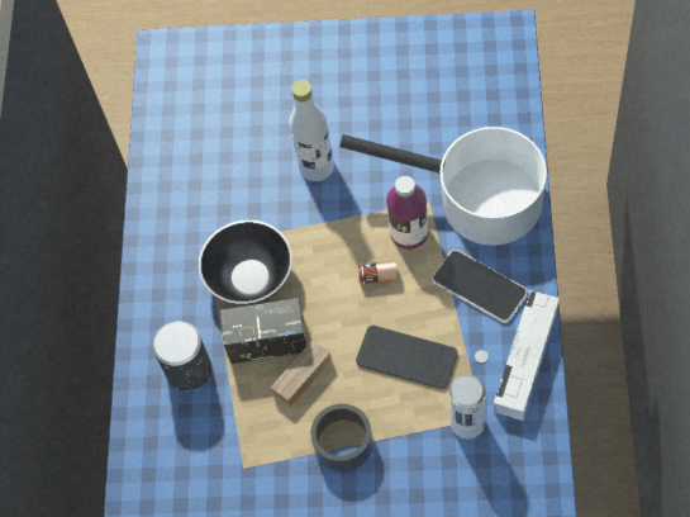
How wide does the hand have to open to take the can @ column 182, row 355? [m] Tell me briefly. Just about 0.07 meters.
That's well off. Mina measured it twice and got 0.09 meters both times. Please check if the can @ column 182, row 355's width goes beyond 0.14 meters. no
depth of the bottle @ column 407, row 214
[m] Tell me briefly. The depth is 2.87 meters.
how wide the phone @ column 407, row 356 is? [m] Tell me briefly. 0.09 meters
